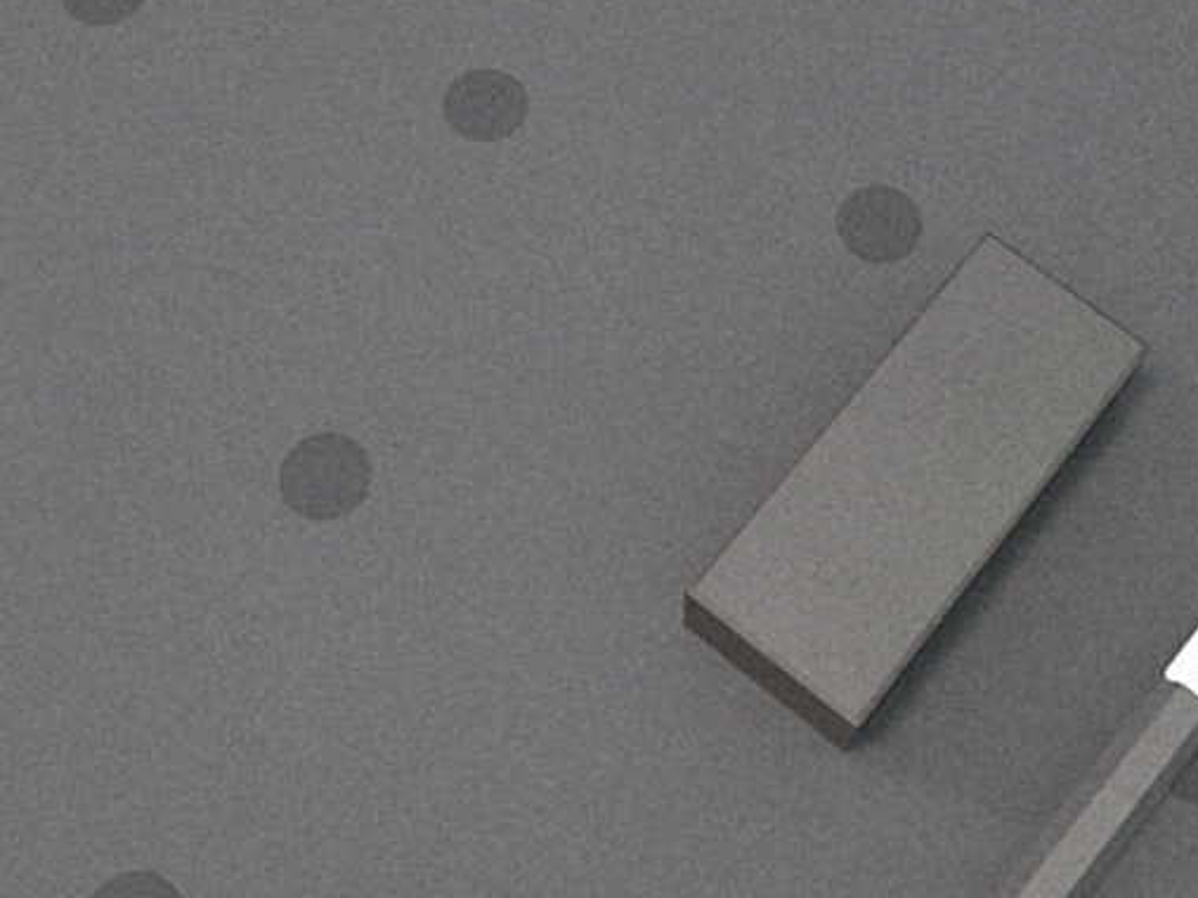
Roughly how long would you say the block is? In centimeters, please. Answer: 5.9 cm
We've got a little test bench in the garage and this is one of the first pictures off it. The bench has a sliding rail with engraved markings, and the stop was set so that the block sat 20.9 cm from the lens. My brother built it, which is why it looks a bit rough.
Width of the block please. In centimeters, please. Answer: 2.4 cm
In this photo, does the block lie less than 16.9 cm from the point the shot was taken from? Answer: Nope
